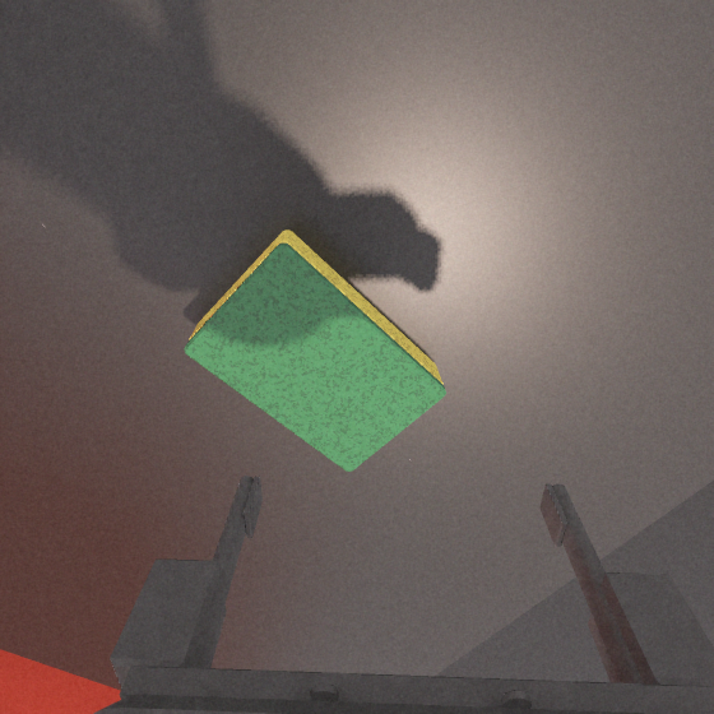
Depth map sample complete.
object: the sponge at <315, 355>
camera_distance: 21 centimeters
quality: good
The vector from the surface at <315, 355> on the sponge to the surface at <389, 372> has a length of 3.3 centimeters.
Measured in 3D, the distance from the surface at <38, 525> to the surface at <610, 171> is 33.9 centimeters.
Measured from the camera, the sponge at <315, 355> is 21 centimeters away.
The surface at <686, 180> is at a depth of 20.9 centimeters.
